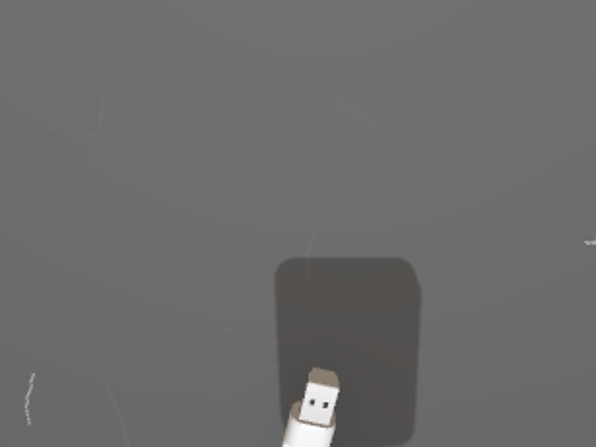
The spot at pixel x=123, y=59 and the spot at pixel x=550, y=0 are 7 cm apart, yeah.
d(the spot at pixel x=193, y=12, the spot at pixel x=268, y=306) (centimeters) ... 5
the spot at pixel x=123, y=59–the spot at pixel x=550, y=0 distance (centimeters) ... 7
